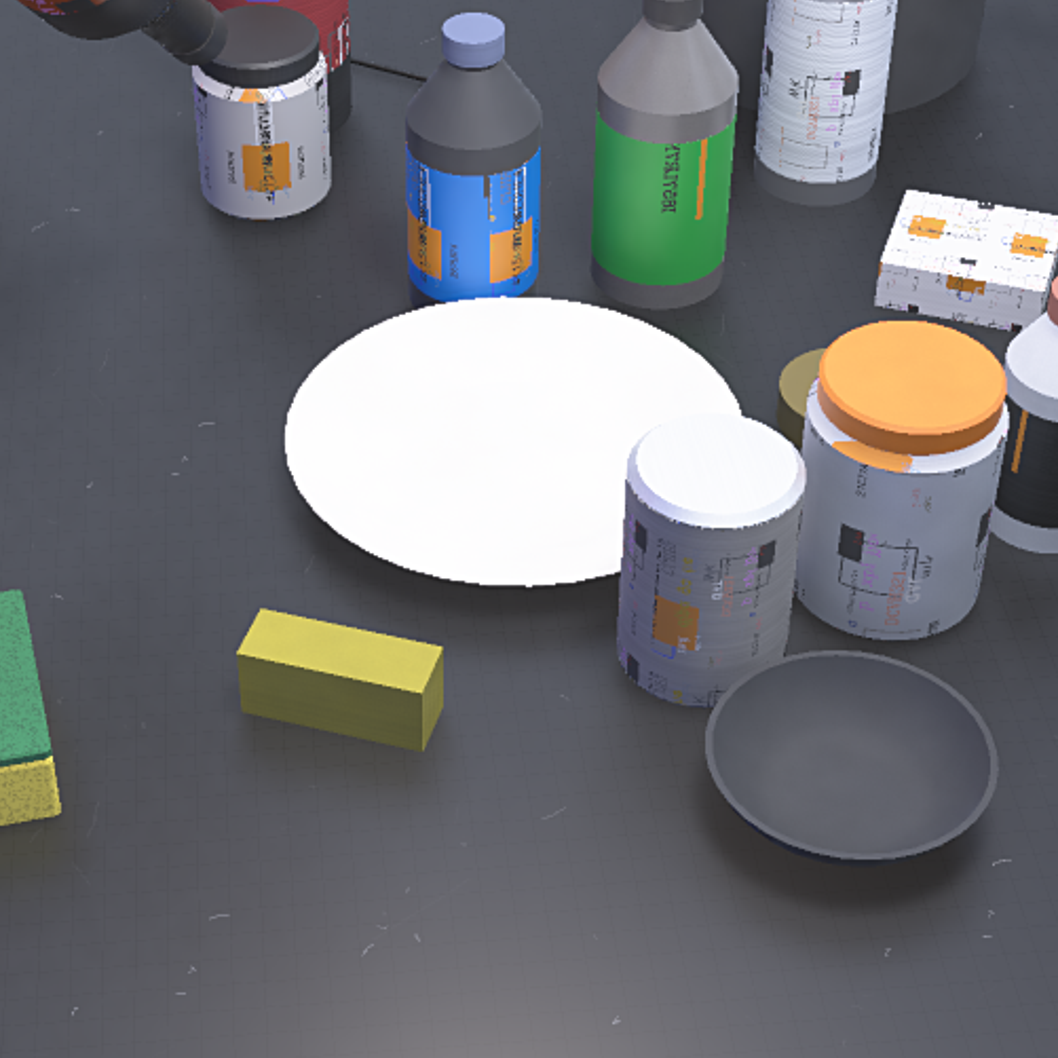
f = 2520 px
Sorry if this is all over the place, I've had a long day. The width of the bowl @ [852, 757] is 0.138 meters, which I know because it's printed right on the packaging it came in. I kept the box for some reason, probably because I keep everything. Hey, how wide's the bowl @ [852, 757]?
0.138 meters.
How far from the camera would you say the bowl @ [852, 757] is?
About 1.247 meters.
